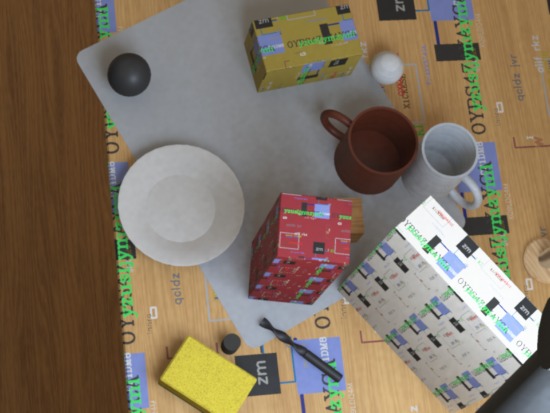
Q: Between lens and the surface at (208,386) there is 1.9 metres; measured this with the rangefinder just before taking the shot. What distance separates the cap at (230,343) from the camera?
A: about 1.93 metres
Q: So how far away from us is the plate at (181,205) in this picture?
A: about 2.01 metres
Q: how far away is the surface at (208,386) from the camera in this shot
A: 1.9 metres
